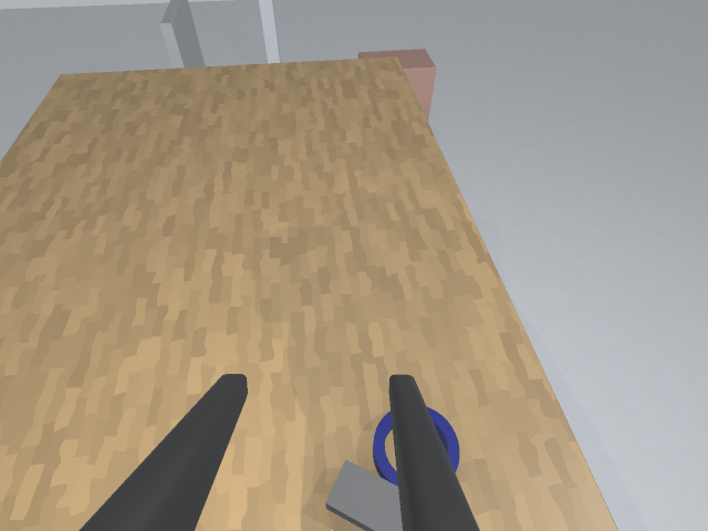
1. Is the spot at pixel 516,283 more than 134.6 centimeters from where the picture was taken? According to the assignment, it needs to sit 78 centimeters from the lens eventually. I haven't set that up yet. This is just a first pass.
Yes.
